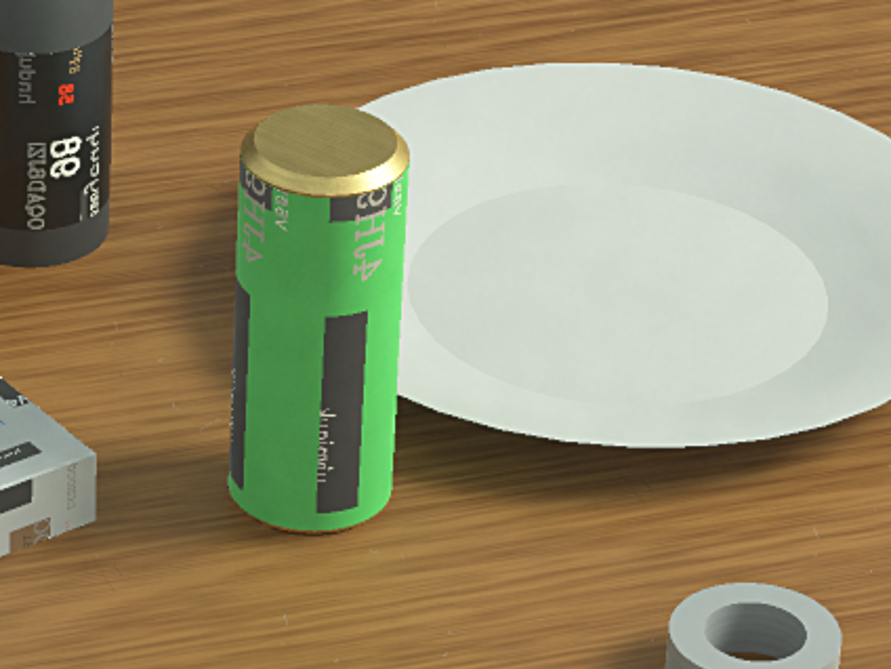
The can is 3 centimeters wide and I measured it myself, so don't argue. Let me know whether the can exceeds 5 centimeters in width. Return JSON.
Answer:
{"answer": false}
